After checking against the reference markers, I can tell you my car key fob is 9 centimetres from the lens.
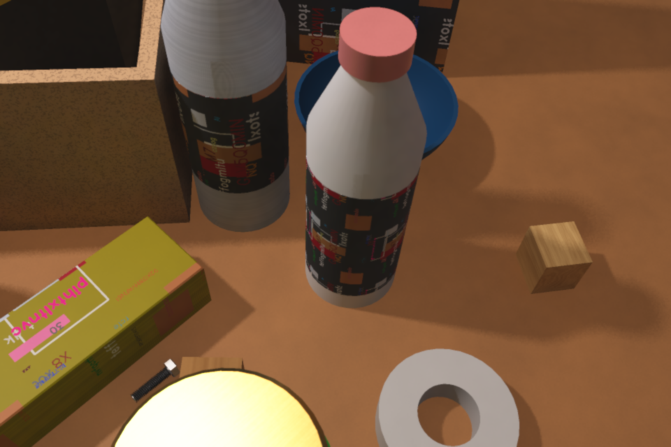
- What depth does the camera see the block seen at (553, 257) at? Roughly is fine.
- 36 centimetres
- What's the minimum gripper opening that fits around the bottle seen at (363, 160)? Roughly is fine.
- 5 centimetres
